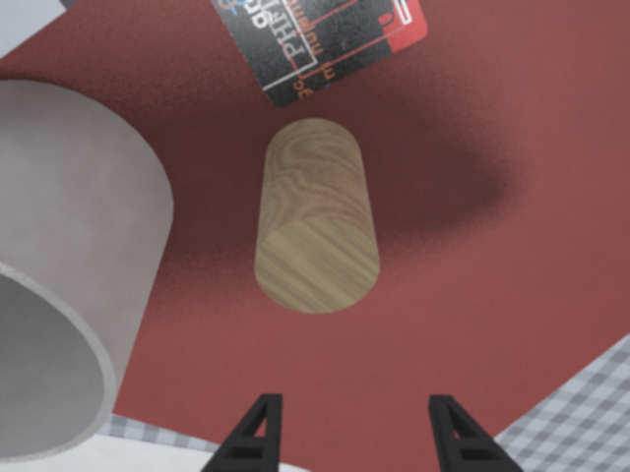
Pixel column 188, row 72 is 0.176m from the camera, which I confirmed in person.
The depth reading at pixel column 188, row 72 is 0.176m.
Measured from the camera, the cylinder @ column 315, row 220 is 0.141m away.
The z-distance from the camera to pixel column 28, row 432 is 0.169m.
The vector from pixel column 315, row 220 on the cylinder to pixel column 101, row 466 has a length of 1.656m.
